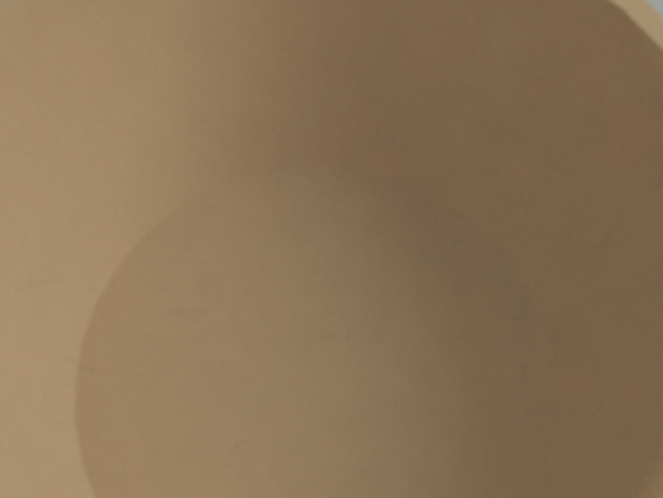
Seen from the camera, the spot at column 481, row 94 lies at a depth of 0.401 m.
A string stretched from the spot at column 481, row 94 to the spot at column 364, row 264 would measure 0.029 m.
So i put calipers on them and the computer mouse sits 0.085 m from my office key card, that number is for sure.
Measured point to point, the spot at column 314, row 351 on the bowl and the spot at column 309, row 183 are 0.024 m apart.
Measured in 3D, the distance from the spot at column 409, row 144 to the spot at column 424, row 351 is 0.029 m.
